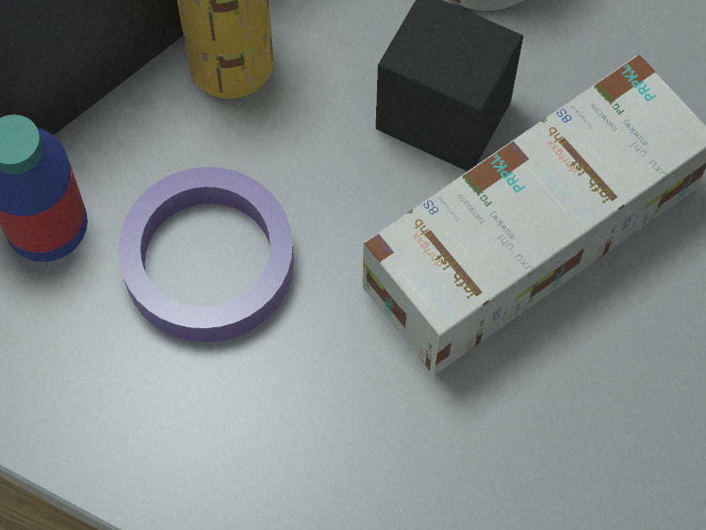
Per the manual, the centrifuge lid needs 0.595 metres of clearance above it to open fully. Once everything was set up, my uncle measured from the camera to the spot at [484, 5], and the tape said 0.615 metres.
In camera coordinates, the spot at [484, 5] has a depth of 0.615 metres.
